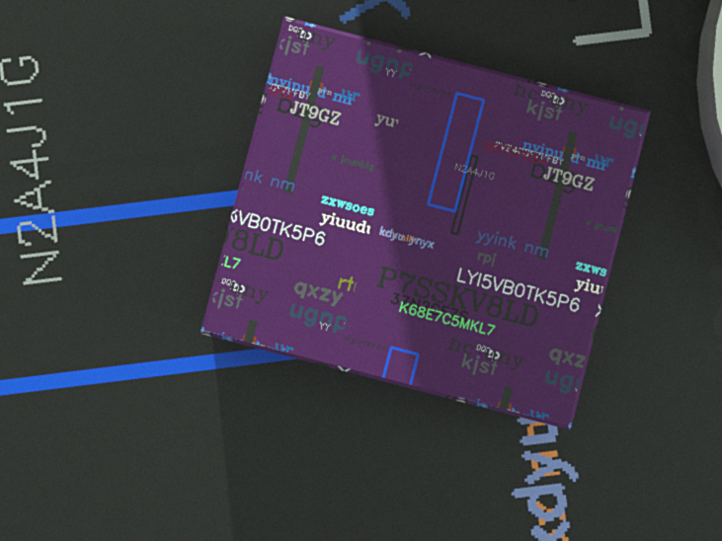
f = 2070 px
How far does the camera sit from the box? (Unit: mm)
That's 440mm.

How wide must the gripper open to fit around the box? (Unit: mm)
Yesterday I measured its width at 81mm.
I'll go with the given 81mm.

